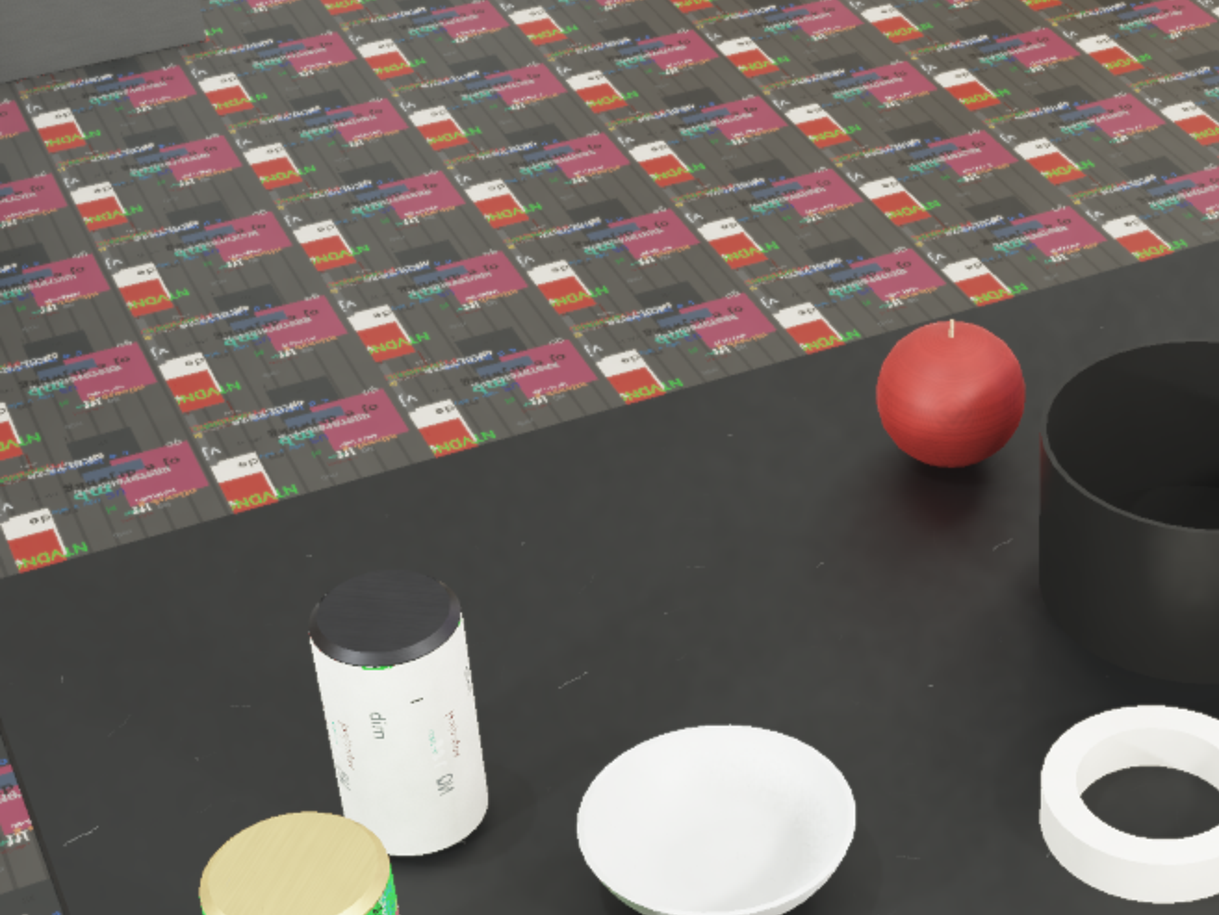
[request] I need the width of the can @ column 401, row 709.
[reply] 65 millimetres.
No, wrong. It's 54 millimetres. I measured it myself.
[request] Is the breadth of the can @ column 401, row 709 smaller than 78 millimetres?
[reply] Yes.
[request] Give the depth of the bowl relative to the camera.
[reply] 959 millimetres.
